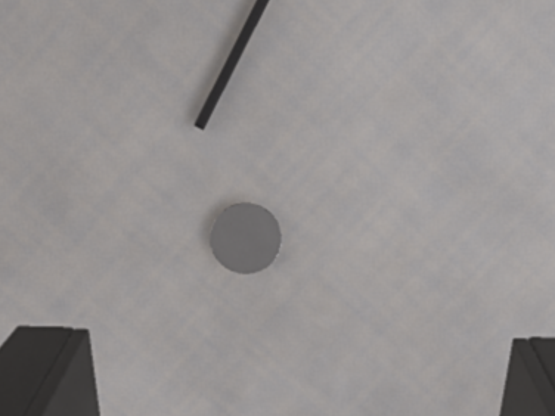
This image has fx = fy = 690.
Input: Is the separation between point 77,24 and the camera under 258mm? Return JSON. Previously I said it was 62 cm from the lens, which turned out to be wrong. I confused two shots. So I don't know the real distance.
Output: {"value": true}
